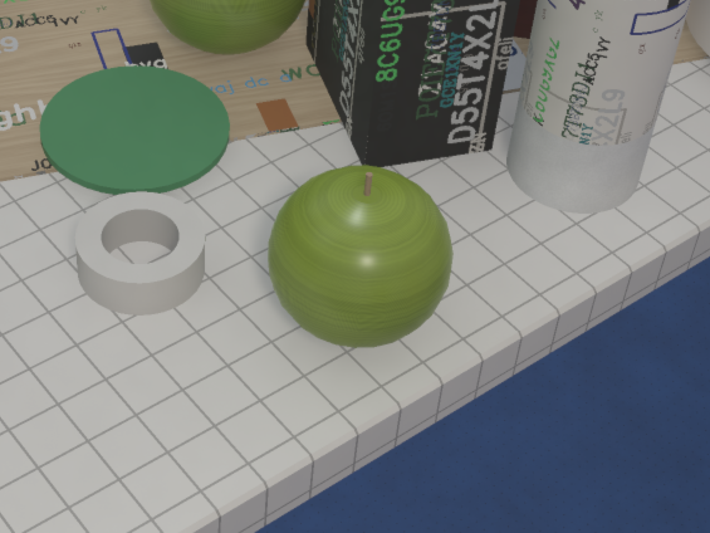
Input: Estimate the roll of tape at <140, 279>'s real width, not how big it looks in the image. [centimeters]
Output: 5.1
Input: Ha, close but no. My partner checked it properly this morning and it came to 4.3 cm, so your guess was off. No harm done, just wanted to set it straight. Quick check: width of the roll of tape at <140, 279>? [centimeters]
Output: 4.3
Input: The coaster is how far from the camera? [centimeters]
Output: 57.3
